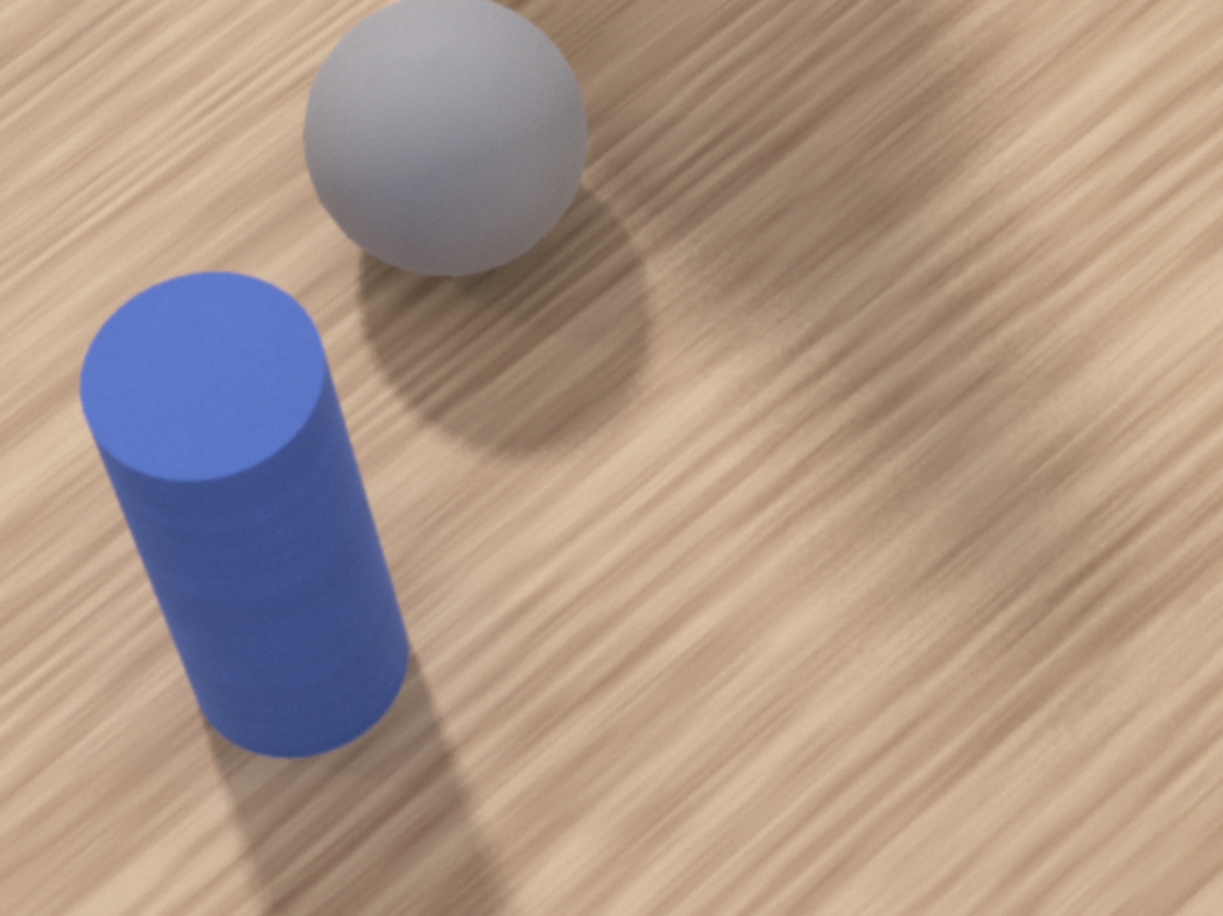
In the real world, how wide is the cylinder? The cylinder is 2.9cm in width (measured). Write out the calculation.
Actual size ≈ 2.9 cm (your figure)
No estimate is needed, so the answer is 2.9 cm.
